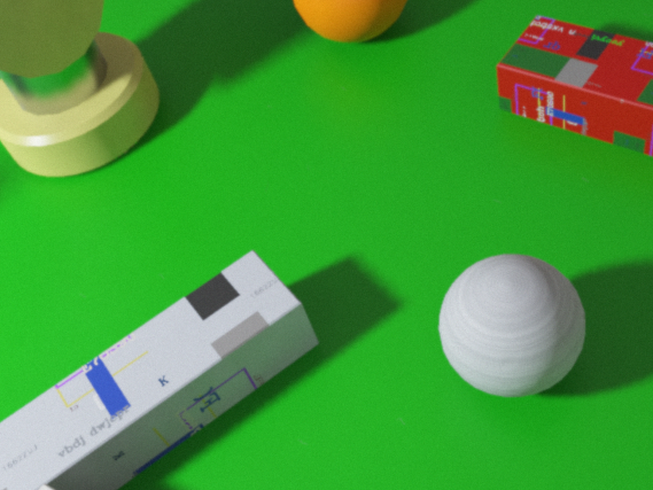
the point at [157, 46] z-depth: 60.9 cm
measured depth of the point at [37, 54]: 48 cm
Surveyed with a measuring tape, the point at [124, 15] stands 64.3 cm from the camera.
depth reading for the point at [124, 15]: 64.3 cm
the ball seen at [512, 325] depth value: 33.5 cm
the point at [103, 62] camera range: 54.2 cm
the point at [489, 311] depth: 34 cm
